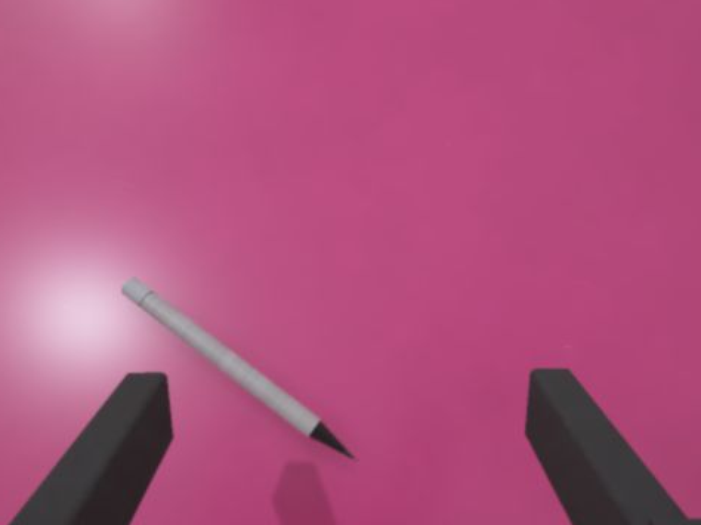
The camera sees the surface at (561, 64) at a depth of 32.5 cm.
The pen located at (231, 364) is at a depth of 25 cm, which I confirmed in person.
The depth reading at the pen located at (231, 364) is 25 cm.
